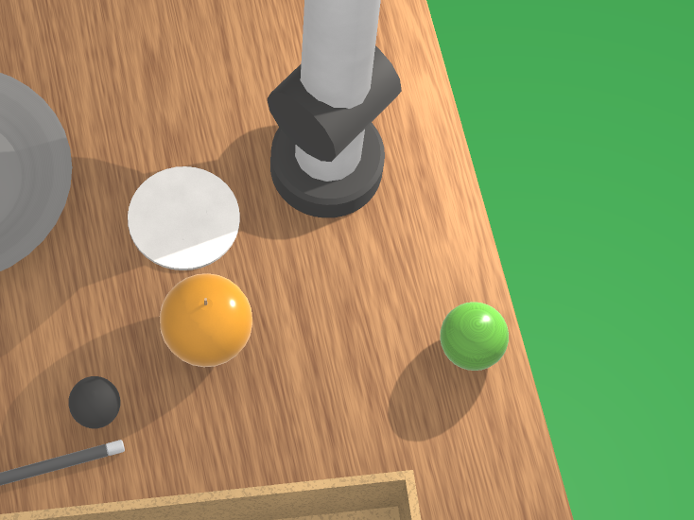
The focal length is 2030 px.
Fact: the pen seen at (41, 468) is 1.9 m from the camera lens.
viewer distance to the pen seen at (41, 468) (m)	1.9
